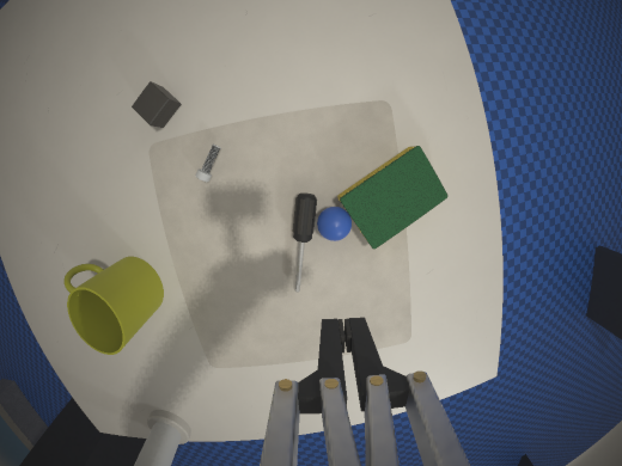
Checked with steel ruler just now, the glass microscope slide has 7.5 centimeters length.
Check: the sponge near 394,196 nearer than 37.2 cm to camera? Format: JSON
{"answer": true}
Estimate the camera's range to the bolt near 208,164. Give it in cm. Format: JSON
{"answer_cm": 32.2}
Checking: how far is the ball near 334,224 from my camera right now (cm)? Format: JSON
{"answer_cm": 31.6}
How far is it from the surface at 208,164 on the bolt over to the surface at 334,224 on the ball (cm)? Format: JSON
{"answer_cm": 16.1}
